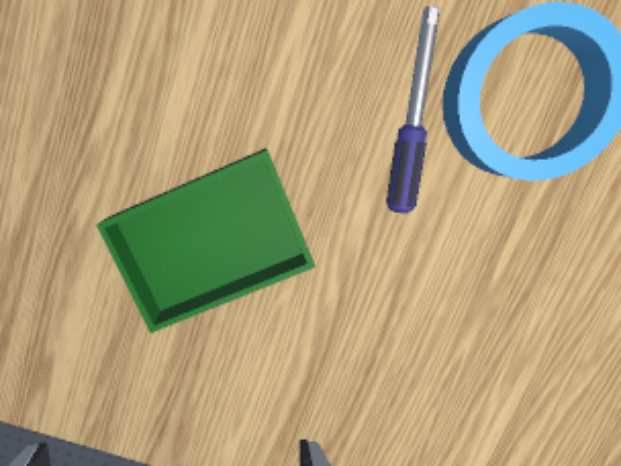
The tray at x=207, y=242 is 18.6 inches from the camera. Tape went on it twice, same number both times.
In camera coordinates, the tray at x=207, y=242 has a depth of 18.6 inches.
